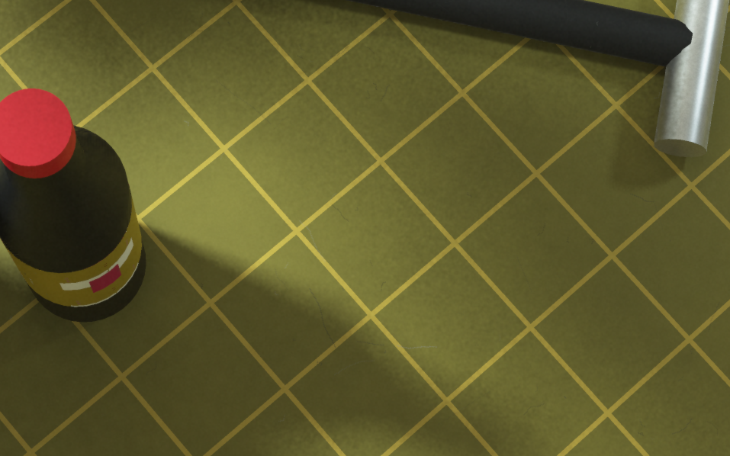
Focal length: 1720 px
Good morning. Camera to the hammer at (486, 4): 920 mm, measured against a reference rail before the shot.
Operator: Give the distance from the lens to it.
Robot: 920 mm.
